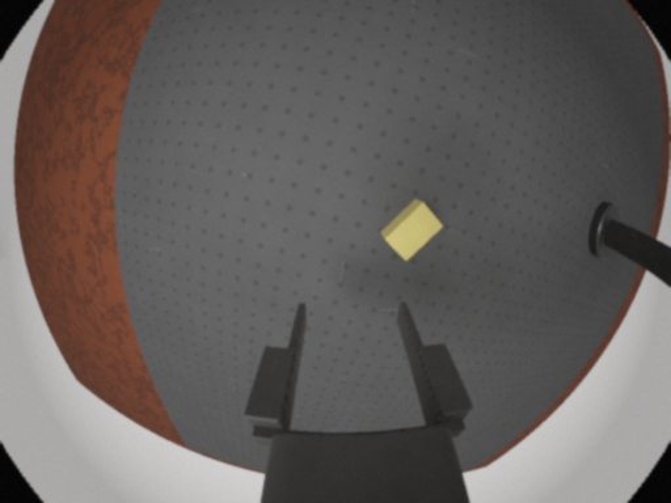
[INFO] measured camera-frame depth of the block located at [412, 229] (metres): 0.195
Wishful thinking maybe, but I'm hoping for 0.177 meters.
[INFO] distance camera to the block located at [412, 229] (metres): 0.195
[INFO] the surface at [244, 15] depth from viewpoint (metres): 0.139
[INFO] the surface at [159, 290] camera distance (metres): 0.247
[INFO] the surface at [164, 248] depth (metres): 0.226
